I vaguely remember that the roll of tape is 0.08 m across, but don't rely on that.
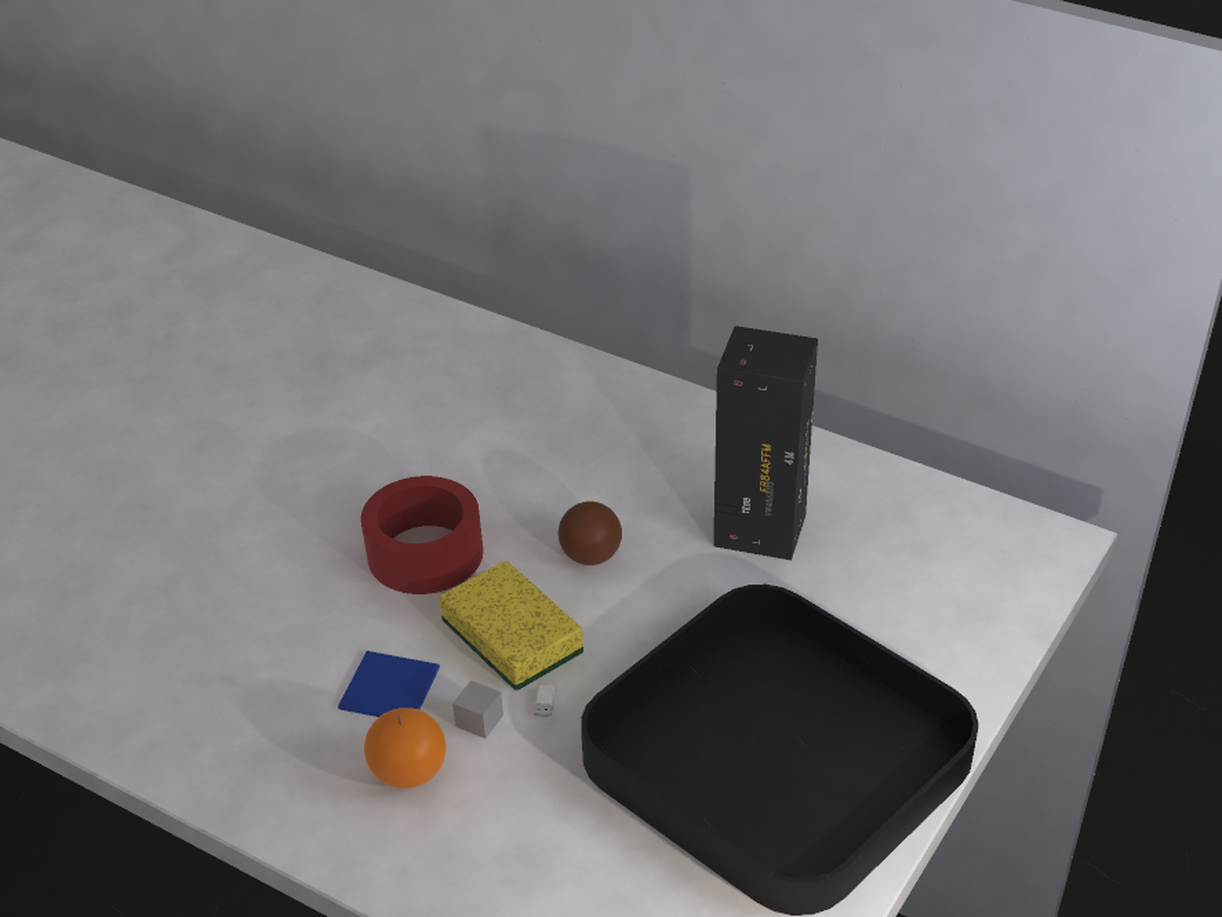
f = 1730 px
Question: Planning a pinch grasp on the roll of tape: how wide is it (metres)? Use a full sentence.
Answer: The true width of the roll of tape is 0.1 m.

